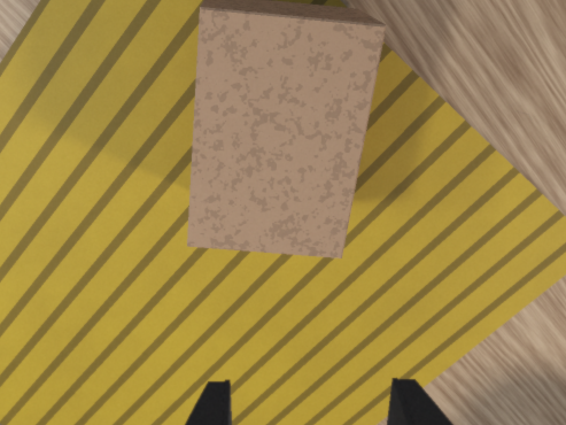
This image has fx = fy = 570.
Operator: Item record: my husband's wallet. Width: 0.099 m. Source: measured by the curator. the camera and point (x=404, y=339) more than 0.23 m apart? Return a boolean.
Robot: true
